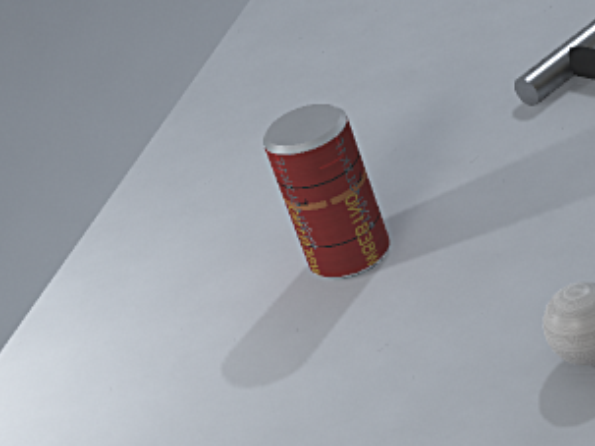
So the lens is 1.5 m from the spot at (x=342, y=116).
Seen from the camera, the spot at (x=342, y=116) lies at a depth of 1.5 m.
